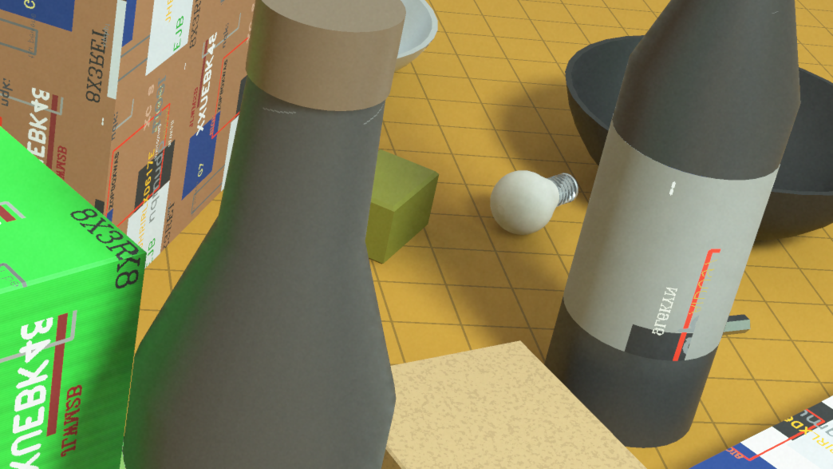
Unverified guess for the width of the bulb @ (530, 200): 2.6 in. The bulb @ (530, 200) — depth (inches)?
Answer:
approx. 27.7 in
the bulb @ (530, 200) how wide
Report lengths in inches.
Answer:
approx. 1.3 in
